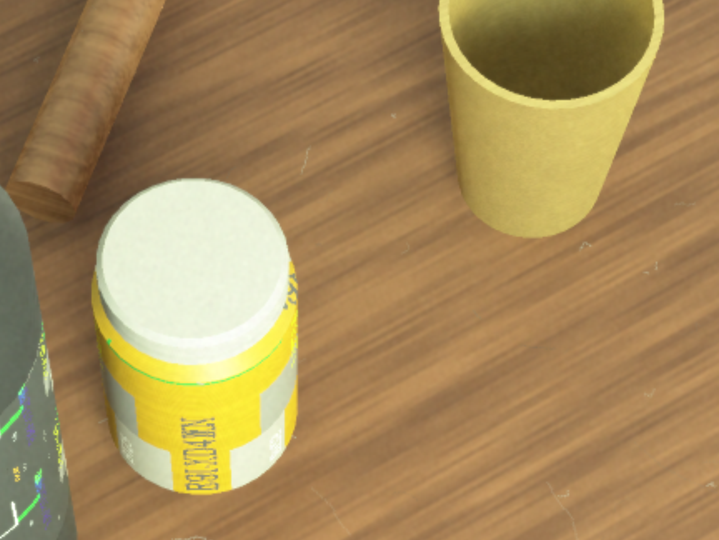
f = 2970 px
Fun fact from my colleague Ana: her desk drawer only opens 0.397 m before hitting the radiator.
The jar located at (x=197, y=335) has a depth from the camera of 0.859 m.
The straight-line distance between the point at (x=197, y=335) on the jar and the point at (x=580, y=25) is 0.191 m.
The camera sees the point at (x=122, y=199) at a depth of 1.002 m.
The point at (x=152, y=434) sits 0.913 m from the camera.
